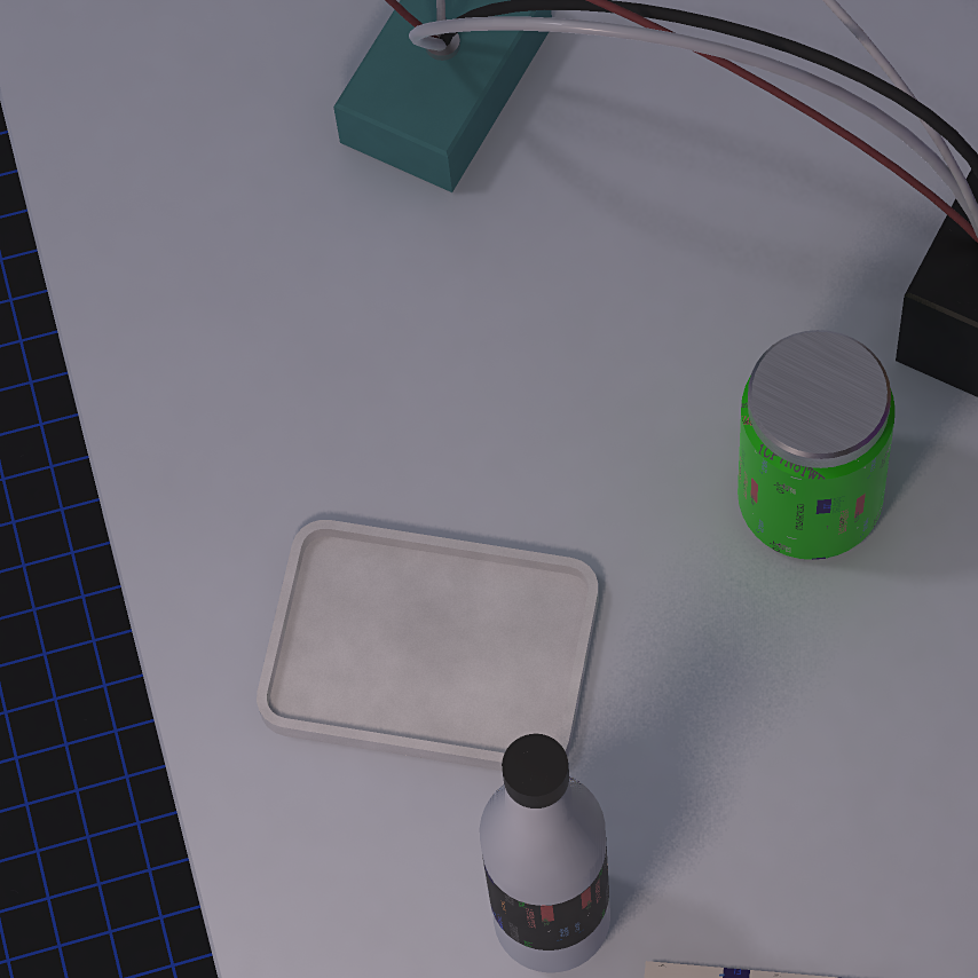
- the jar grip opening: 8 cm
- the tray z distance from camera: 179 cm
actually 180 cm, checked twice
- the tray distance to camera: 180 cm
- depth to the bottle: 159 cm
